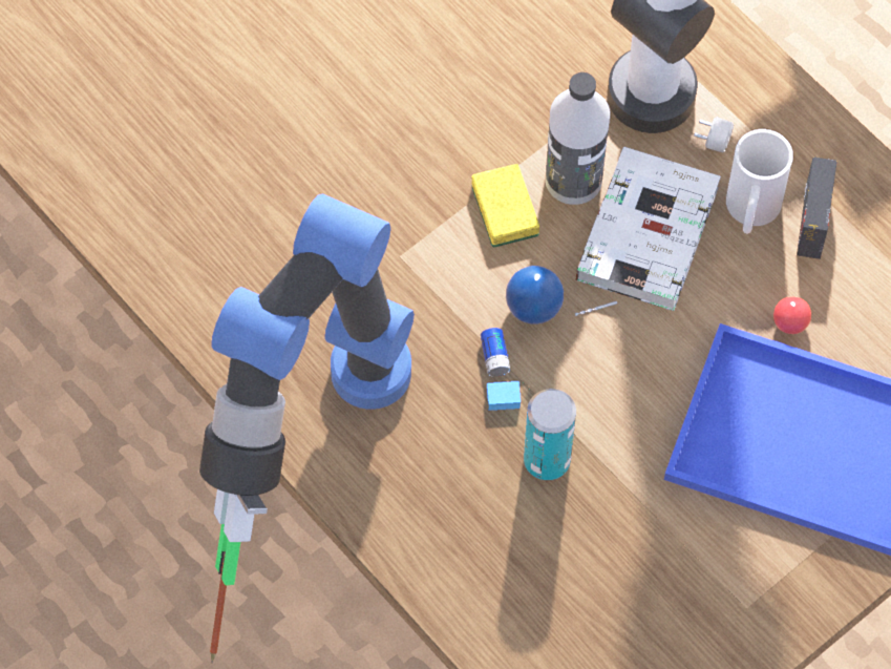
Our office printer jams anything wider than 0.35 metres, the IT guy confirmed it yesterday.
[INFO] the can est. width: 0.05 metres
